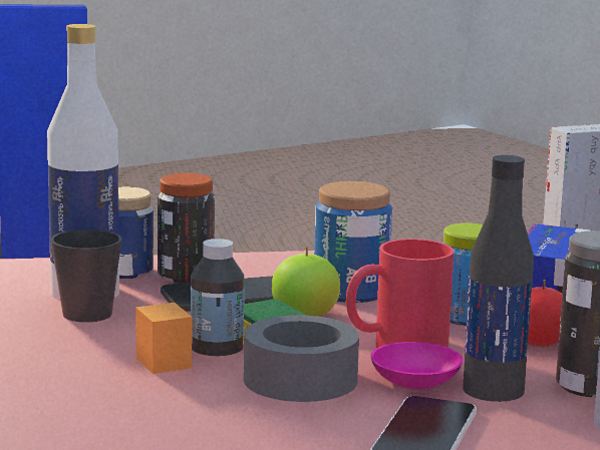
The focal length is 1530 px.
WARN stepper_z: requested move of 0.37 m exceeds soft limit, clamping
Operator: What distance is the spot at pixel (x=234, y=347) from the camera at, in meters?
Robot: 1.55 m
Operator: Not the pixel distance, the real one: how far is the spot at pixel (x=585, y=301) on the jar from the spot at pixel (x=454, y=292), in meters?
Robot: 0.24 m
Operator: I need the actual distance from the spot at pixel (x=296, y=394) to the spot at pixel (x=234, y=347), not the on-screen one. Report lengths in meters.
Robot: 0.14 m
